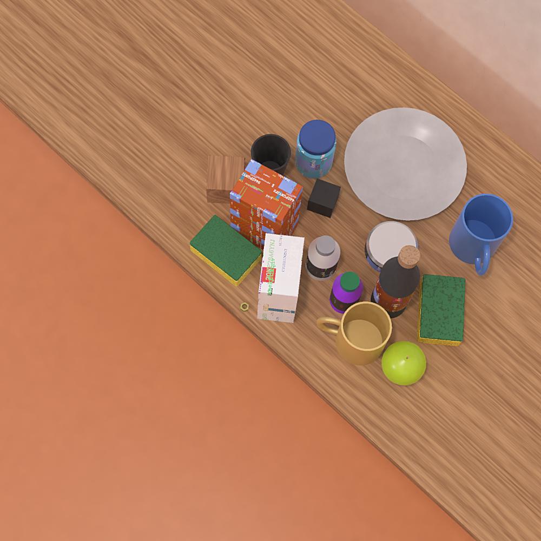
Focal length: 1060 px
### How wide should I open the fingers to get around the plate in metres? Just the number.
0.21

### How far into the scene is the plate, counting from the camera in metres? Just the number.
1.82

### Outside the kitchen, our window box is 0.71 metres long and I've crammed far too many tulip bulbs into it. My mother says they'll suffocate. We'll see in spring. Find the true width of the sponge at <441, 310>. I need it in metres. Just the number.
0.07

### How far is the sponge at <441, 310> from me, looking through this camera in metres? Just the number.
1.71

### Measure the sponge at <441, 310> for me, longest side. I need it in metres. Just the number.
0.11

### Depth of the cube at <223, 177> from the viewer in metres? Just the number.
1.74

